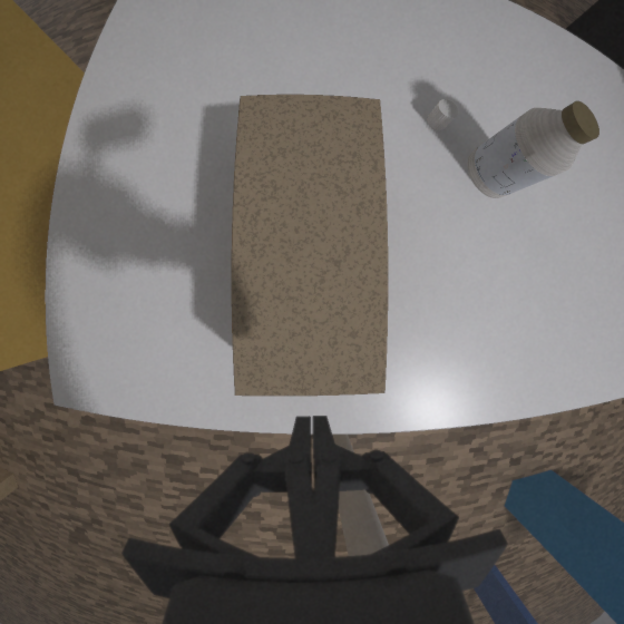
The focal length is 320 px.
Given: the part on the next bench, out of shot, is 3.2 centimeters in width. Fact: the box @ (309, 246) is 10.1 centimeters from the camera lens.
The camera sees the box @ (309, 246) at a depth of 10.1 centimeters.
